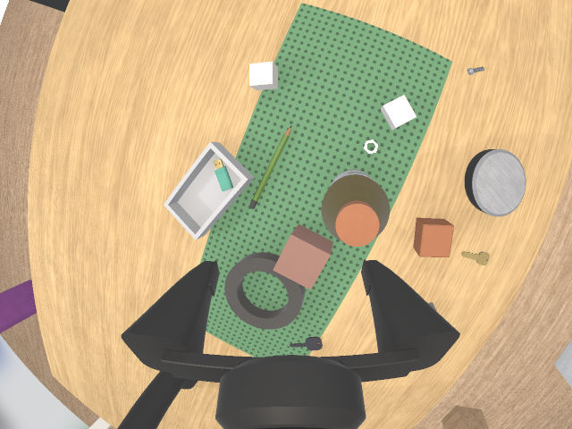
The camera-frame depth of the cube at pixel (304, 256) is 33 cm.
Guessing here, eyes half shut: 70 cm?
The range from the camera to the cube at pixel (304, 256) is 33 cm.
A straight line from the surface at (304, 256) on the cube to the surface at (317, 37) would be 29 cm long.
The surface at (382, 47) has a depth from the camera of 31 cm.
